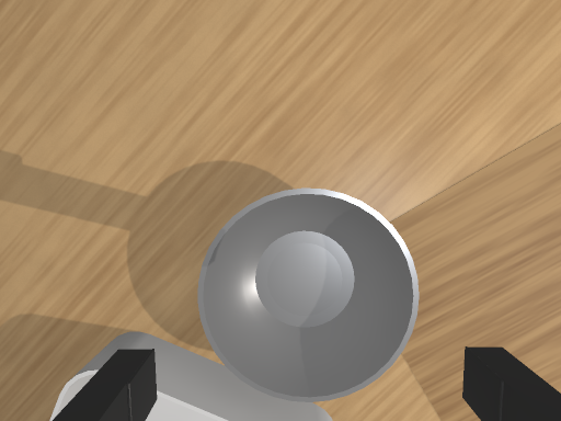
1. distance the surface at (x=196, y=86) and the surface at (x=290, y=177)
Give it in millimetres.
80 mm
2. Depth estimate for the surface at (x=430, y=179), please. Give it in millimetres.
213 mm
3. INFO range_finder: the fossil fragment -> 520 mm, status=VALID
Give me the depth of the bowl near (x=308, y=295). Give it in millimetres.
218 mm
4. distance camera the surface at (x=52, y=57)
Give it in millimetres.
211 mm
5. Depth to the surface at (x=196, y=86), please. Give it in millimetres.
211 mm
